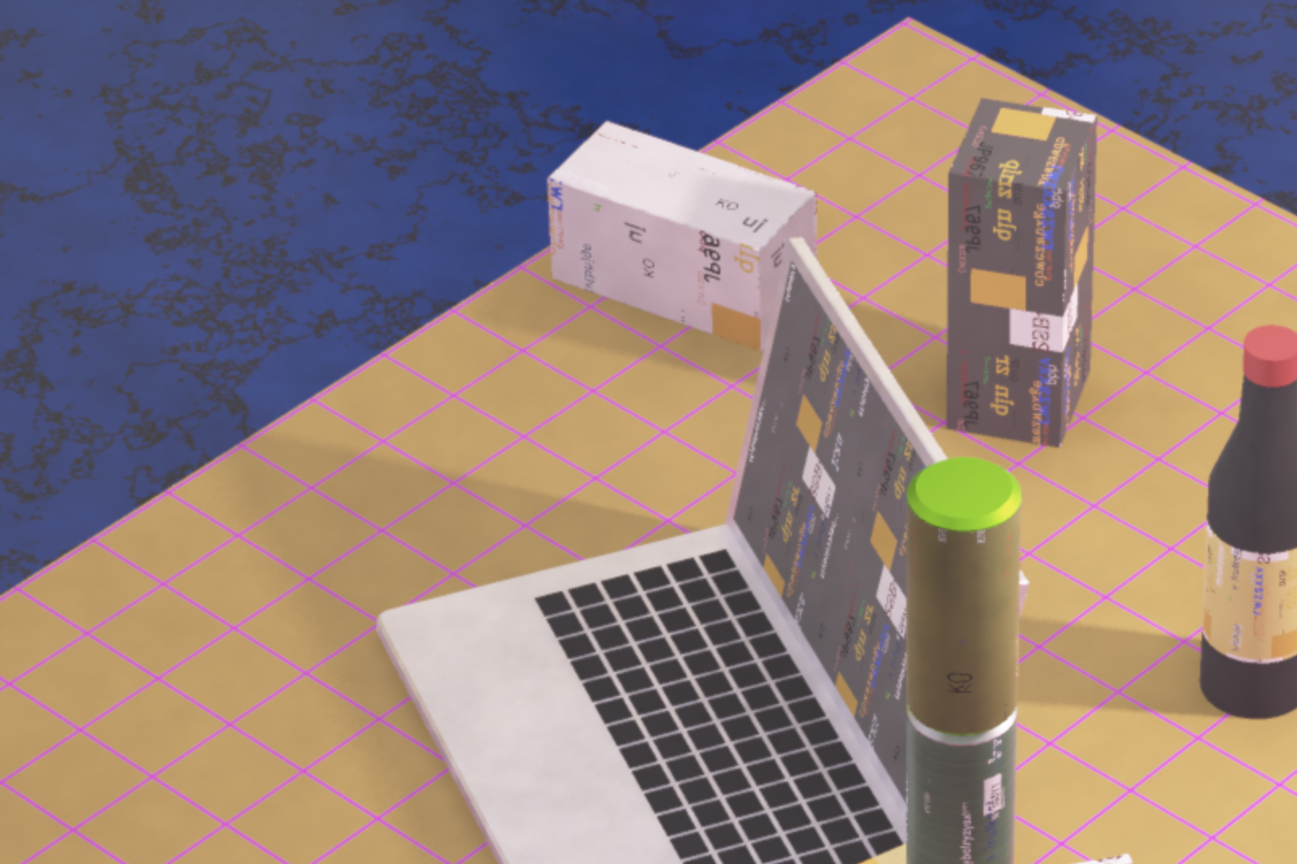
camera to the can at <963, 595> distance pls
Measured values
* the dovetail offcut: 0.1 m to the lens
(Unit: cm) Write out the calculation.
Real size: about 5.2 cm
Endpoints: (906, 596), (1018, 596)
Size in the image = 1018 - 906 = 112 px
Focal length: about 5990 px
Depth = focal length * real size / size in the image = 5990 * 5.2 / 112 = 278.1 cm
